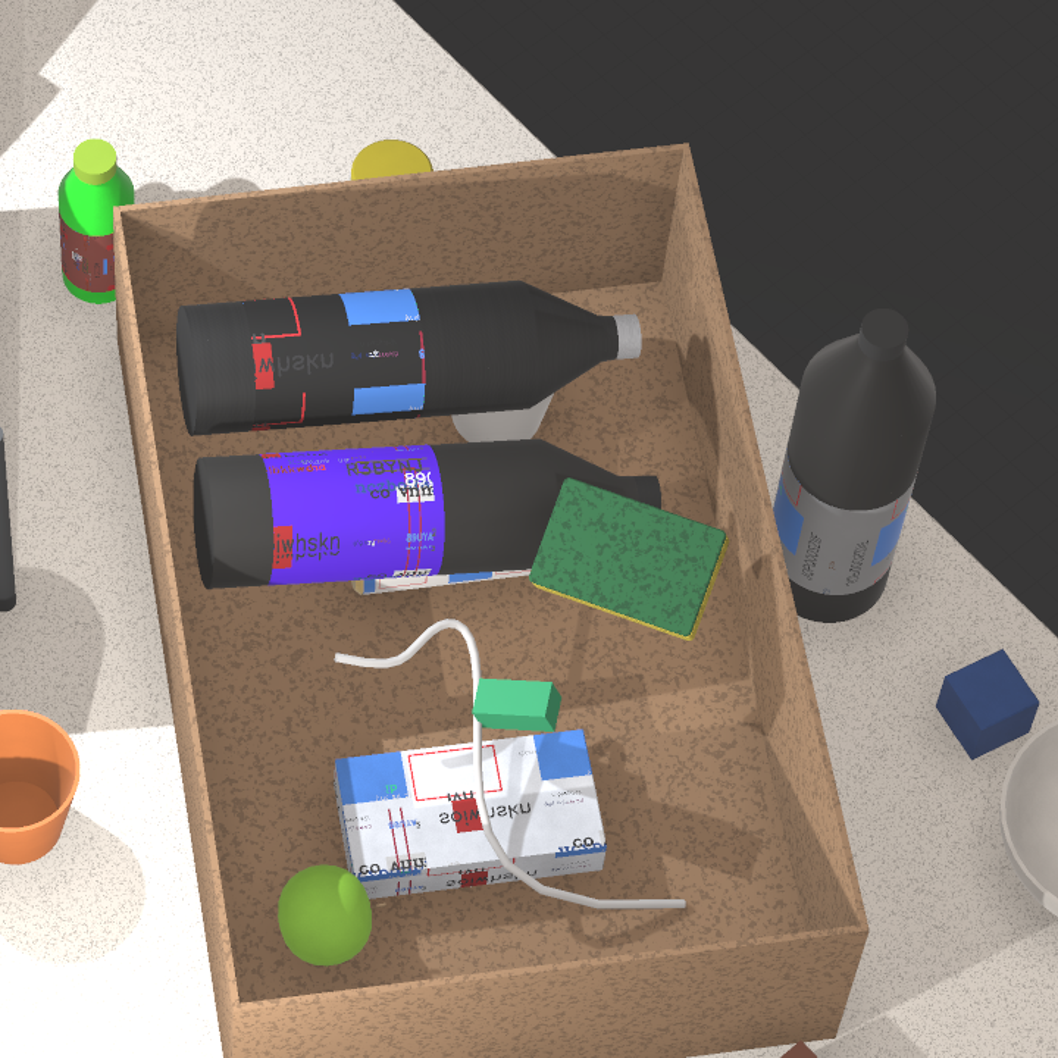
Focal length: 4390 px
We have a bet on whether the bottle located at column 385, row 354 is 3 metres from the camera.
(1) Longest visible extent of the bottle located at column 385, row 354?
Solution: My estimate is 0.3 metres.
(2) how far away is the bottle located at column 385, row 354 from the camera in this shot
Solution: Maybe 2.9 metres.
